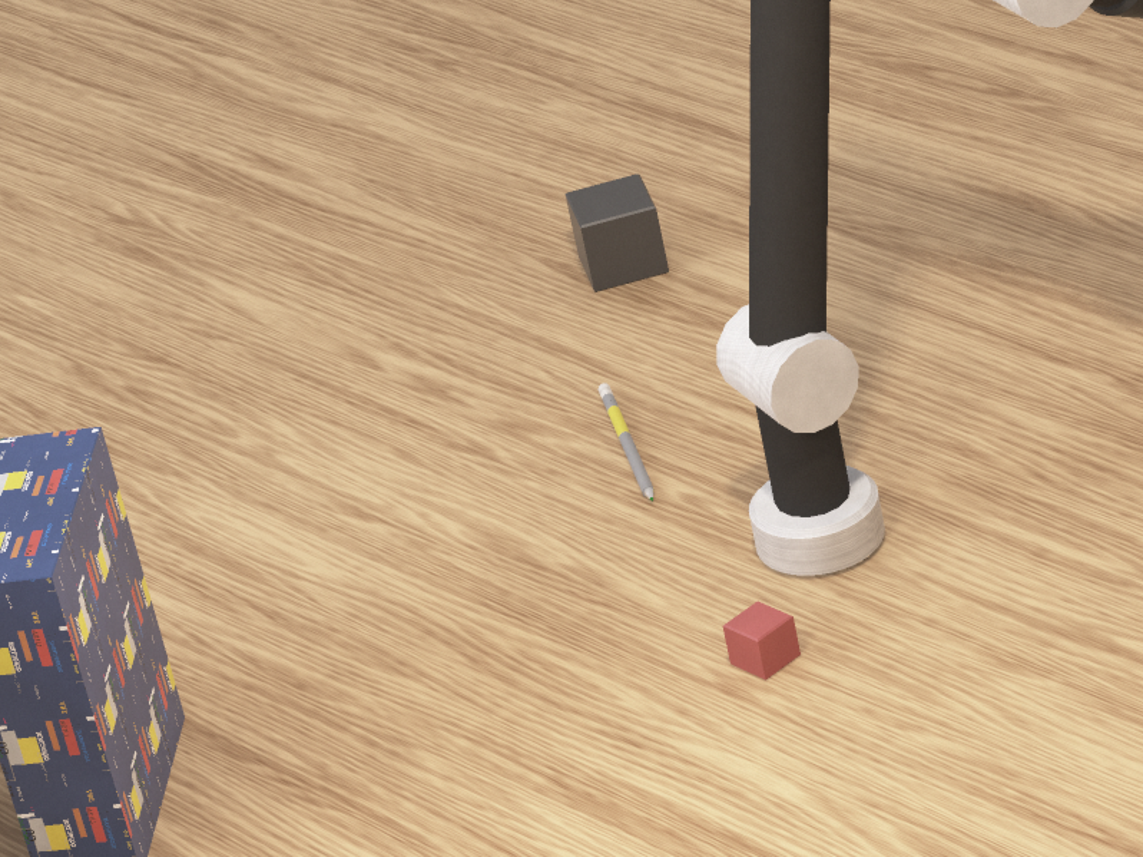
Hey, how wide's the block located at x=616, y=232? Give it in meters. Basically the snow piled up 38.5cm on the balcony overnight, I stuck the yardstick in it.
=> That'd be about 0.06 meters.
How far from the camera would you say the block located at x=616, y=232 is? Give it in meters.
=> 2.92 meters.
